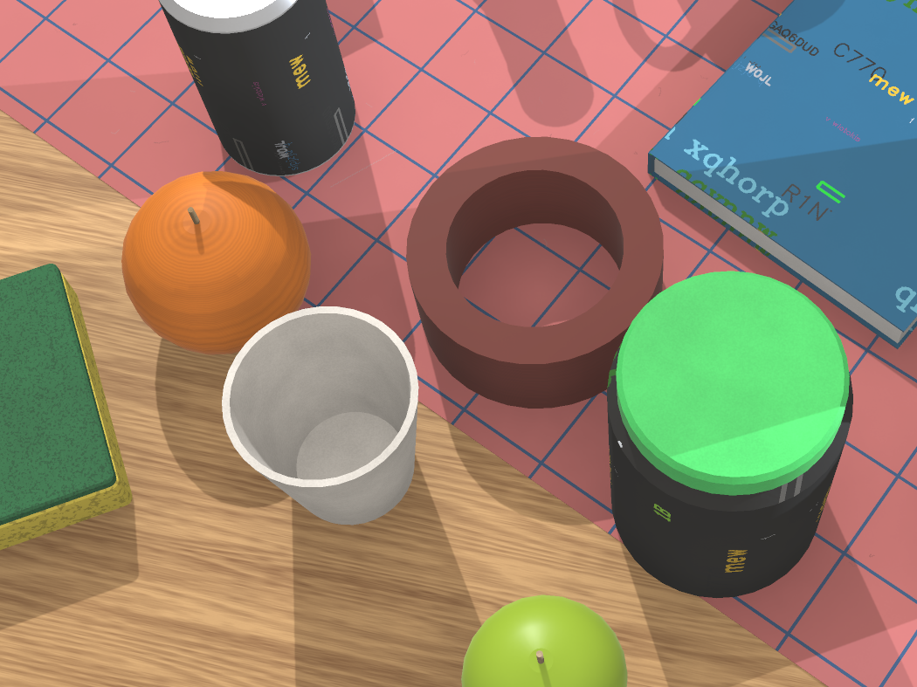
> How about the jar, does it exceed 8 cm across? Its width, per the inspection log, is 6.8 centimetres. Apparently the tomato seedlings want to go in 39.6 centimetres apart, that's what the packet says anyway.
No.
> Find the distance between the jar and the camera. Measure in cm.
That's 44.6 cm.
